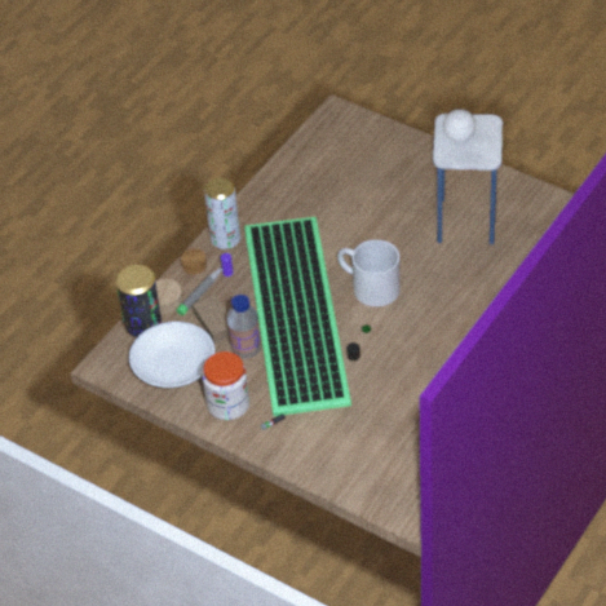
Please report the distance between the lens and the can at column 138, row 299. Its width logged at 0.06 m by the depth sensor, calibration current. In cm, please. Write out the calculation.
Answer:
Physical size = 6.0 cm (from the question)
Edges: (120, 303), (157, 297)
Size in the image = sqrt((157 - 120)^2 + (303 - 297)^2) = 37 px
Focal length ≈ 1890 px
Distance from the camera = focal length * physical size / size in the image = 1890 * 6.0 / 37 = 306.5 cm
